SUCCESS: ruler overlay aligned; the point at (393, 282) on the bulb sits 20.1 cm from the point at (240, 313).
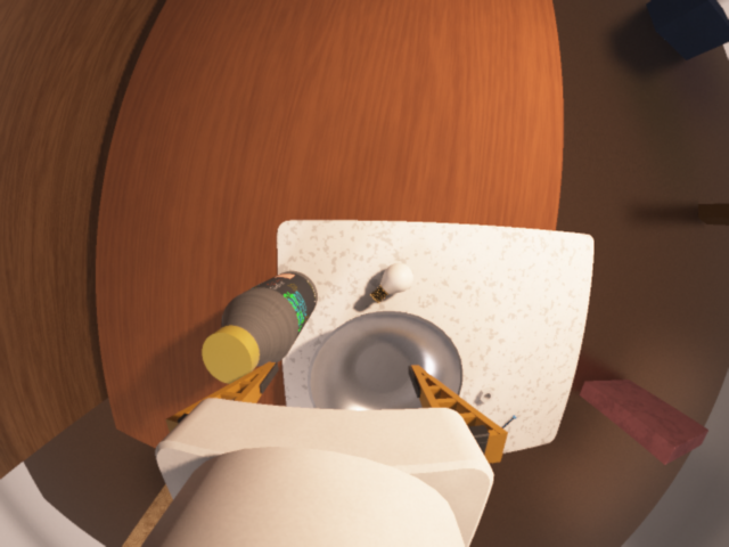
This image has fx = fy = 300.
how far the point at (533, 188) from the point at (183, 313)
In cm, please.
58.4 cm
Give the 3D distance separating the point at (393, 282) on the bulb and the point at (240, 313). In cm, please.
20.1 cm
